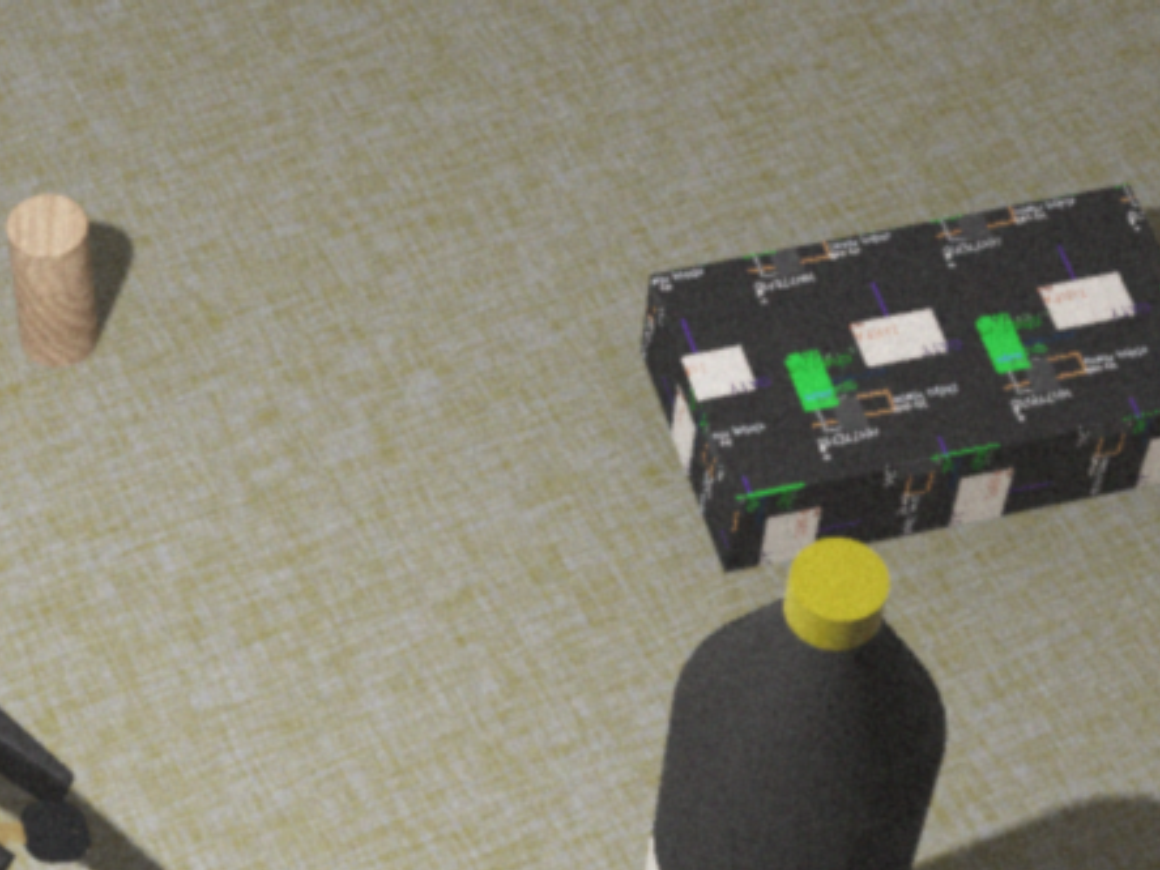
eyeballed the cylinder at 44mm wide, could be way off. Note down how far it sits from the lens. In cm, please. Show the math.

Real span: about 3.2 cm
Endpoints: (13, 285), (91, 276)
Span in pixels = sqrt((91 - 13)^2 + (285 - 276)^2) = 79 px
Focal length: about 3410 px
Distance from the camera = focal length * real span / span in pixels = 3410 * 3.2 / 79 = 138.1 cm
